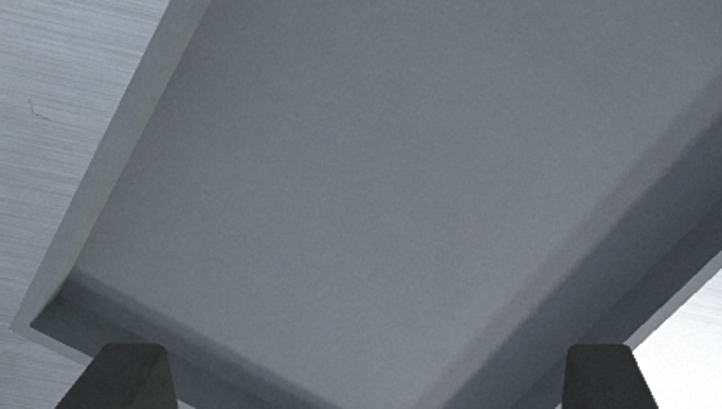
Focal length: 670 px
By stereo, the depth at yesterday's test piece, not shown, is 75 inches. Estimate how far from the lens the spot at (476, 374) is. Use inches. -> 13.3 inches
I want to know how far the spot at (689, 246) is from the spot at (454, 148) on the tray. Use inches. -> 4.6 inches
